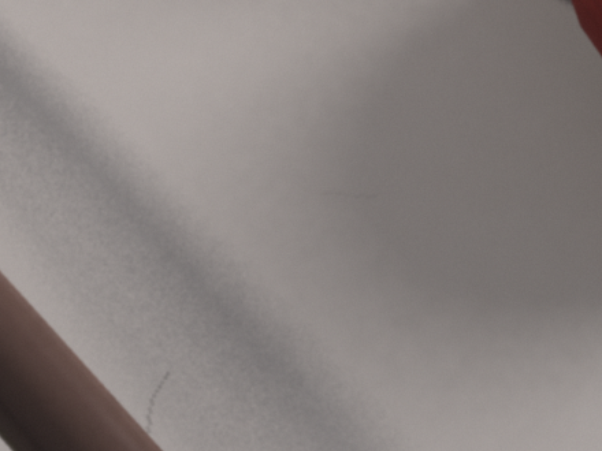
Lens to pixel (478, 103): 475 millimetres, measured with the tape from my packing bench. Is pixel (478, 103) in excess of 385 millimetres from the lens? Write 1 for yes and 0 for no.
1
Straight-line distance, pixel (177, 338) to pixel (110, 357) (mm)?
I get 11 millimetres.
